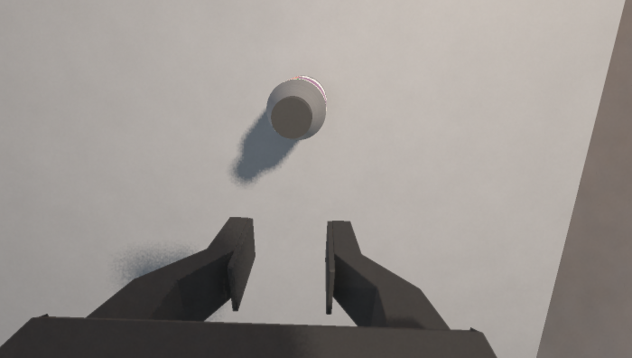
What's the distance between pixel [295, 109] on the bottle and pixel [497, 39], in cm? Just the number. 23.4
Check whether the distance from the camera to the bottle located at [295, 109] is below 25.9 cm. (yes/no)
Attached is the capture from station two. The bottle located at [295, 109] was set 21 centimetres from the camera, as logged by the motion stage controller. yes
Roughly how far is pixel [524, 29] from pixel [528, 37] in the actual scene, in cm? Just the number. 1
